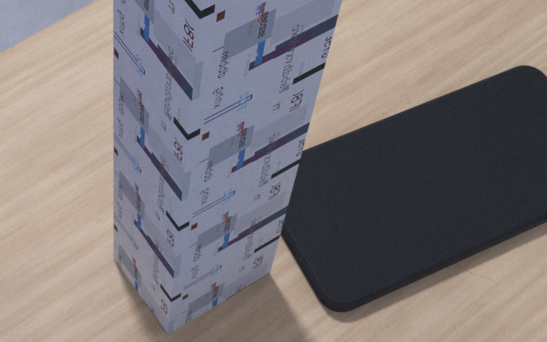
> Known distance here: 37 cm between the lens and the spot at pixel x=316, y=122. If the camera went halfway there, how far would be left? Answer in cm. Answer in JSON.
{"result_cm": 18.5}
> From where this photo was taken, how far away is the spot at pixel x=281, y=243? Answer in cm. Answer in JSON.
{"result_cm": 34.6}
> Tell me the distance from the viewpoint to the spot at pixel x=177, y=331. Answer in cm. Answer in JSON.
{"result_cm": 32.8}
